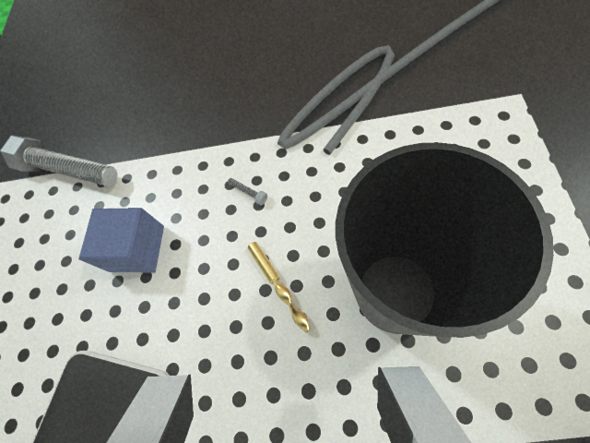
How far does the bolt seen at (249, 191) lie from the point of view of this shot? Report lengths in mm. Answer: roughly 252mm
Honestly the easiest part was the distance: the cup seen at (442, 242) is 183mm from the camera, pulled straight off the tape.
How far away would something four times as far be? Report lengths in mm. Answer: 732mm
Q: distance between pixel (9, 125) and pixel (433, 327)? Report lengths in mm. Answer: roughly 380mm
